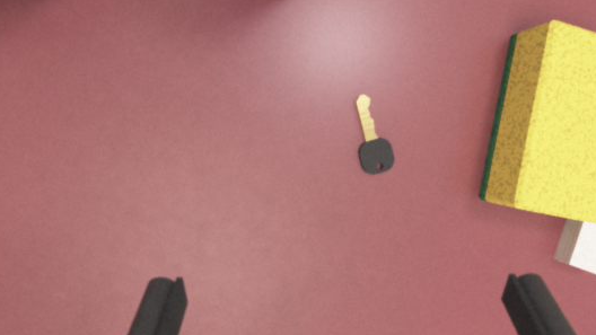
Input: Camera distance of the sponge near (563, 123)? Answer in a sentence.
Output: The sponge near (563, 123) sits about 9.4 inches away.
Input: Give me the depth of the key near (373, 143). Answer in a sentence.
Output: It's about 9.9 inches away.
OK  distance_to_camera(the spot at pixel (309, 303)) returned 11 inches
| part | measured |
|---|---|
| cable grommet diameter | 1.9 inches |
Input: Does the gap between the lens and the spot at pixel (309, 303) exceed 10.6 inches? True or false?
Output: True
